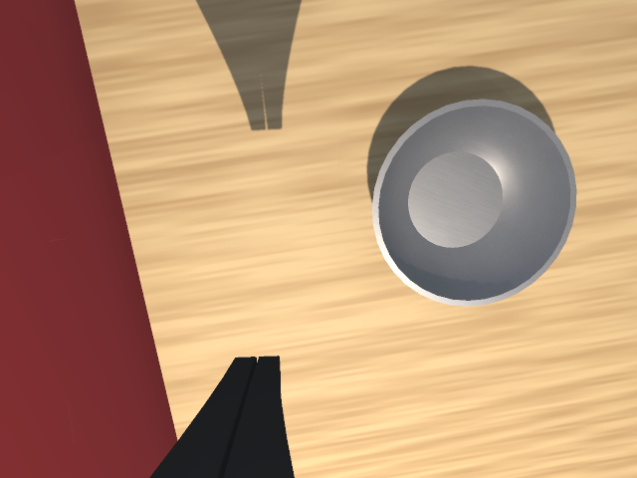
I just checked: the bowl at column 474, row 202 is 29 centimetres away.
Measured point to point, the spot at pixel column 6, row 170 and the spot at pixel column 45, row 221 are 3 centimetres apart.
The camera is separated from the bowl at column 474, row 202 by 29 centimetres.
